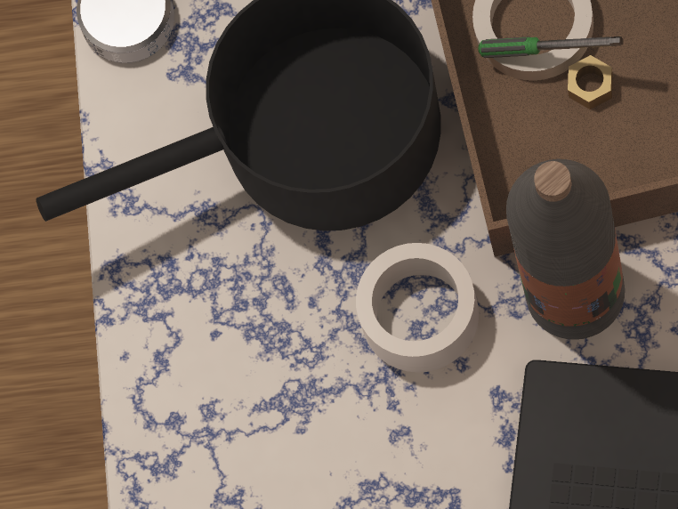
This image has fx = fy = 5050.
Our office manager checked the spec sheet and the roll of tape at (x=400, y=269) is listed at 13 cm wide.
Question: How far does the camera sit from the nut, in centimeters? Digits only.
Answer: 567

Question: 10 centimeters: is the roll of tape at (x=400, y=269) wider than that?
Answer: Yes.

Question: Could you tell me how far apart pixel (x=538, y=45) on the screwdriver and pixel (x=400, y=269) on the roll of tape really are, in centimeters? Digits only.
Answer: 29

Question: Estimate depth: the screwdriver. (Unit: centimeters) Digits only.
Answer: 563

